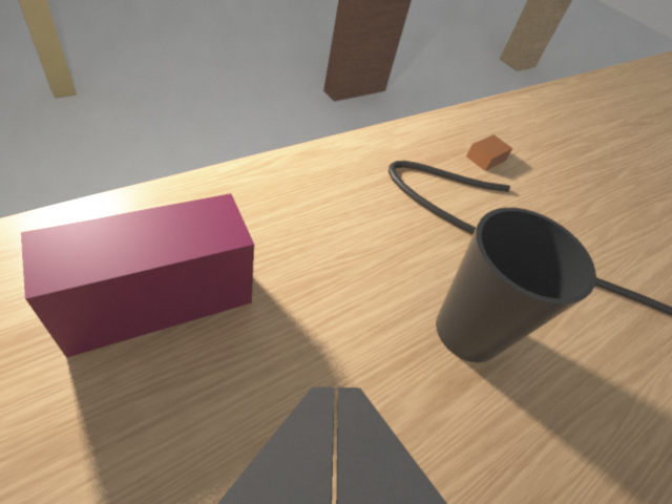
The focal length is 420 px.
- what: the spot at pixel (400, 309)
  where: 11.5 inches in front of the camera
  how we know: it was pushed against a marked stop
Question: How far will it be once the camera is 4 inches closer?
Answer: That comes to 7.5 inches.

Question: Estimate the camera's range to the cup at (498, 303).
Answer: 8.6 inches from the camera.

